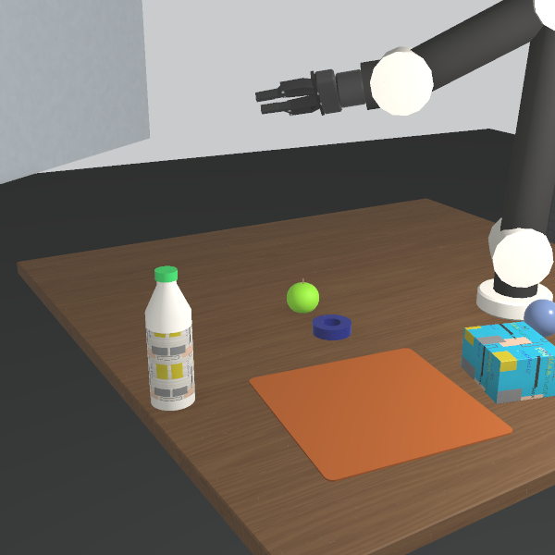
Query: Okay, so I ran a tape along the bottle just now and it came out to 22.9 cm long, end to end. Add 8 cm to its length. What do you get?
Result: Going by the figure you gave, it's 30.9 cm.
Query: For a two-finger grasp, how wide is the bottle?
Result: 6.6 cm
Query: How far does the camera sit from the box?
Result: The camera is 128.5 cm from the box.
